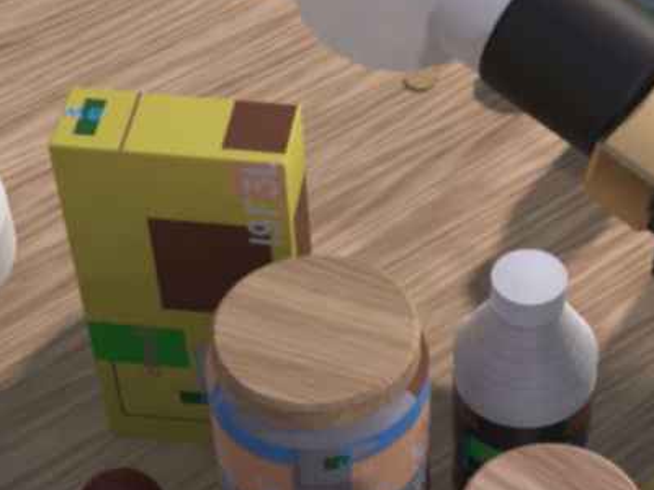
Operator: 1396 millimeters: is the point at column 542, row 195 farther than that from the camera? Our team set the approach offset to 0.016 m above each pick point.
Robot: No
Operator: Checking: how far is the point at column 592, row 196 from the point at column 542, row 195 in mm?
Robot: Looks like 135 millimeters.
